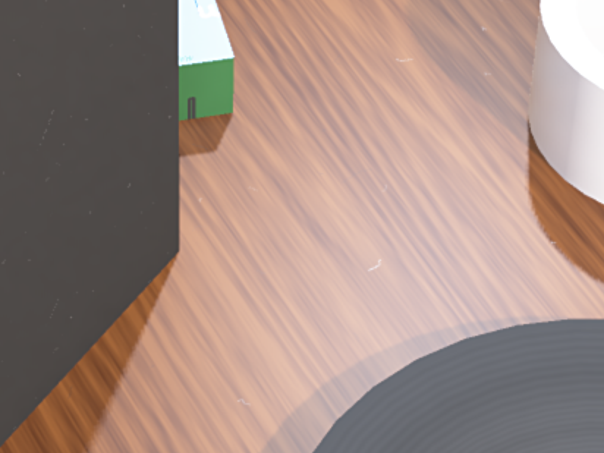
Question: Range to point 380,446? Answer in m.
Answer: 0.784 meters

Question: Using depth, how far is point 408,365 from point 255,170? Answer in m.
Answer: 0.11 meters

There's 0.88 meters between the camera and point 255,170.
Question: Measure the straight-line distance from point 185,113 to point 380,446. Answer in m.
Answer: 0.163 meters

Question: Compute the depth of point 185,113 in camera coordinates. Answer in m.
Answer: 0.893 meters

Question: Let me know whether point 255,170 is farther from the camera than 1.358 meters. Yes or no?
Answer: No

